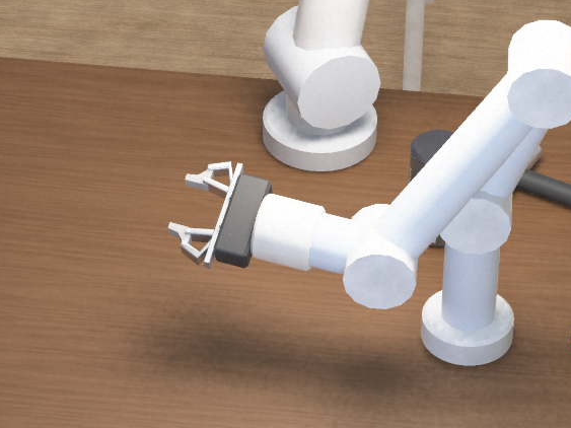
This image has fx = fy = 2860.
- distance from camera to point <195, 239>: 9.9 feet
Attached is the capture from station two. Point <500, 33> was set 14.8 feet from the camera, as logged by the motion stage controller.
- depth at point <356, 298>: 9.2 feet
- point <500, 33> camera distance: 14.8 feet
